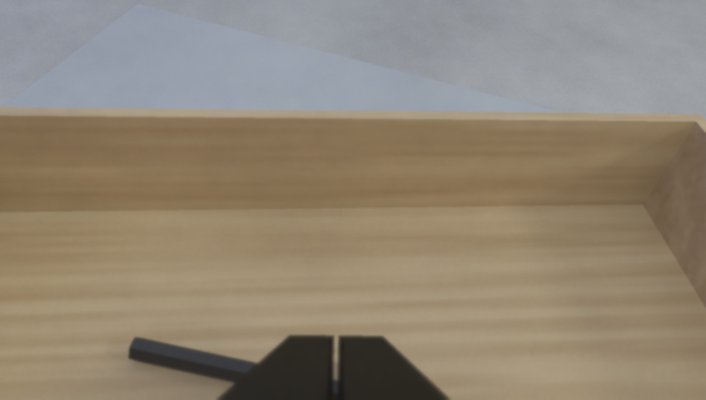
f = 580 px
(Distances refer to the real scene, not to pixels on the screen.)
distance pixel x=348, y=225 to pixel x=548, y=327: 5.4 cm.
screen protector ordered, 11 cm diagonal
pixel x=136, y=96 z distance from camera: 18.3 cm.
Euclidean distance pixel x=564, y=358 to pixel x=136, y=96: 14.5 cm.
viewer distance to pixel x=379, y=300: 13.4 cm.
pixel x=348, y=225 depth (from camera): 14.9 cm.
